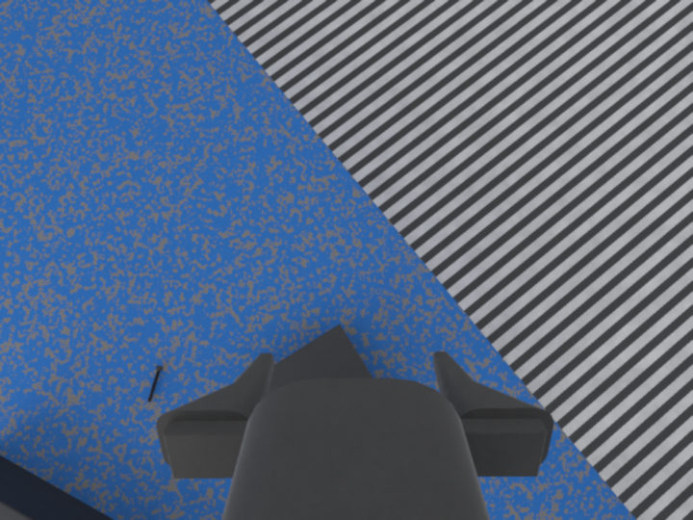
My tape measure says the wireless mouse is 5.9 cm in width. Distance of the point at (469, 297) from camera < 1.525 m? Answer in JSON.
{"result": true}

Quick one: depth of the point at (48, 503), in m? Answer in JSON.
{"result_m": 0.329}

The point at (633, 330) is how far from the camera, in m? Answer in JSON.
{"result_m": 1.269}

